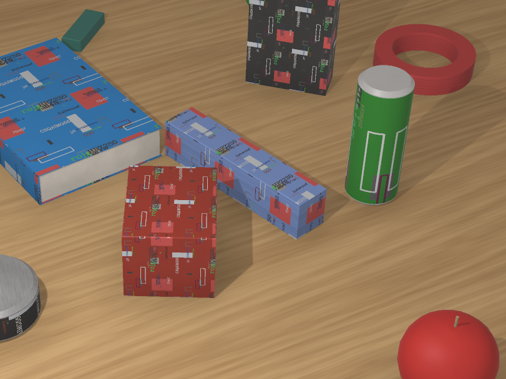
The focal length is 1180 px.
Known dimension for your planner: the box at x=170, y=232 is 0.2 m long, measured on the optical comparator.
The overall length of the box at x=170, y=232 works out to 0.2 m.
